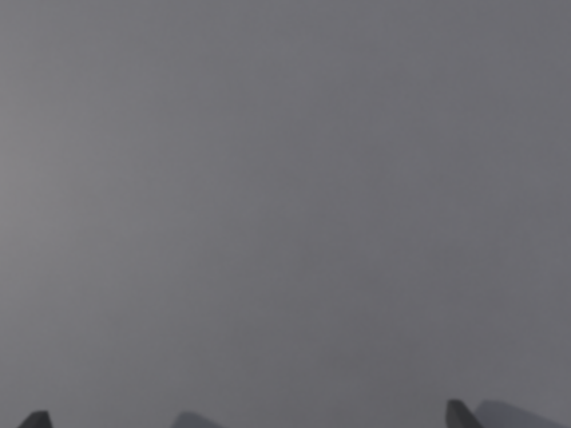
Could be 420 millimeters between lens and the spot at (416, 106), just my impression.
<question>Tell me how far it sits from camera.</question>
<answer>That's 95 millimeters.</answer>
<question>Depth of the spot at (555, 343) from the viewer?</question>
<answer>Maybe 88 millimeters.</answer>
